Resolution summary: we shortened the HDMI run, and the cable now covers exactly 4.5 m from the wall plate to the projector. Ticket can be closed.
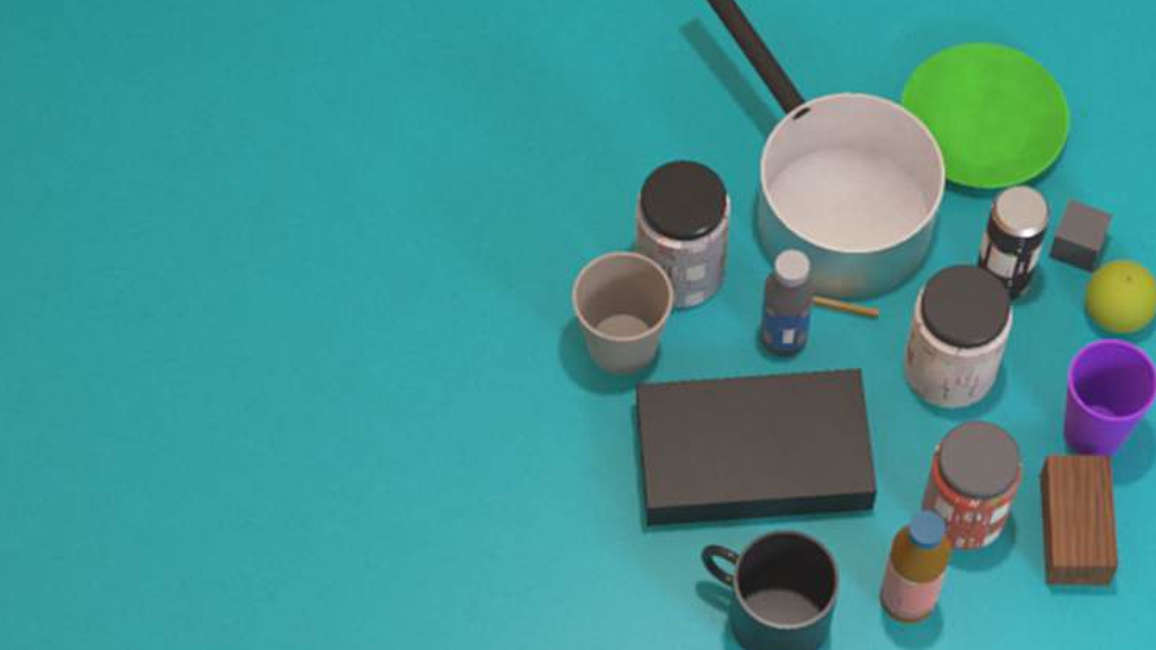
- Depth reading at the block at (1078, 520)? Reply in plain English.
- Relative to the camera, the block at (1078, 520) sits at a depth of 2.35 m.
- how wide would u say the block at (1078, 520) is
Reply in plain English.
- In reality, the block at (1078, 520) is 0.06 m wide.
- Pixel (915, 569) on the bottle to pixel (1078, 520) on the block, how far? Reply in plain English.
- As the crow flies, pixel (915, 569) on the bottle to pixel (1078, 520) on the block is 0.19 m.
